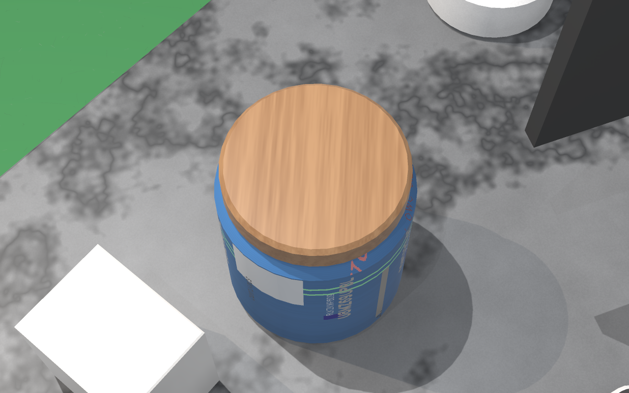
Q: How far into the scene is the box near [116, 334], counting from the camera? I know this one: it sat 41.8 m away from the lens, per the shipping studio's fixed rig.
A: Roughly 41.8 centimeters. The 41.8 m figure must have the wrong number or unit.
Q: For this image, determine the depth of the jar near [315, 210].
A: 40.2 centimeters
